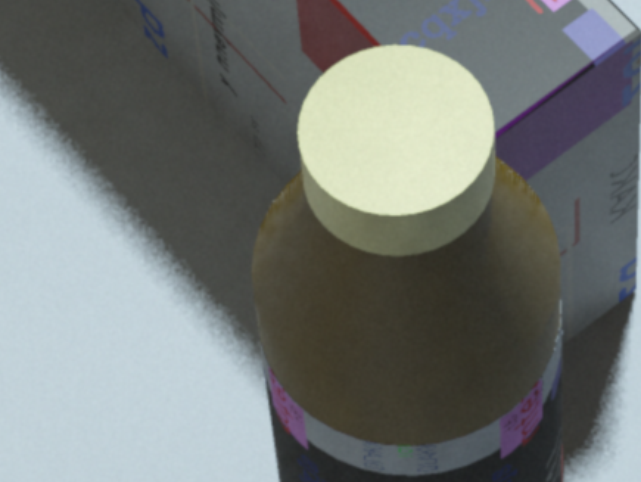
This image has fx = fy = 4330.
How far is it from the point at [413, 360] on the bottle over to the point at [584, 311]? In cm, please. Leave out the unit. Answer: 12.4
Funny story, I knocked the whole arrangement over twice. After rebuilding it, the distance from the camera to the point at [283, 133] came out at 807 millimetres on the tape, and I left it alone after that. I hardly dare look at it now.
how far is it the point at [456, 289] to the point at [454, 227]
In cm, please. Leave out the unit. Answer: 1.6
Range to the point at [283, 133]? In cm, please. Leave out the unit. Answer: 80.7
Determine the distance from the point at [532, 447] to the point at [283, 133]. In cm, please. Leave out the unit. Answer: 10.7
